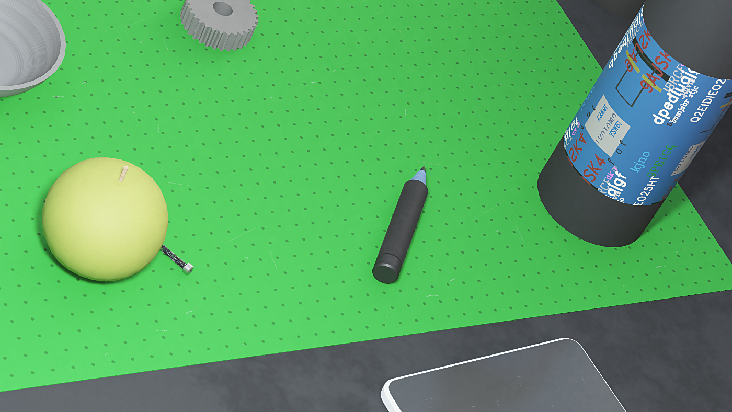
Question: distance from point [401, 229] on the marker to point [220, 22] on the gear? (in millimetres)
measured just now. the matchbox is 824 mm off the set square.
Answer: 184 mm

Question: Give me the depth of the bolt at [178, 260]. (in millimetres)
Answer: 1061 mm

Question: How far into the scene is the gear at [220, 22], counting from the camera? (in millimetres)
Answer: 1199 mm

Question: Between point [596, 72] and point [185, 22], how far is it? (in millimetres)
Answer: 304 mm

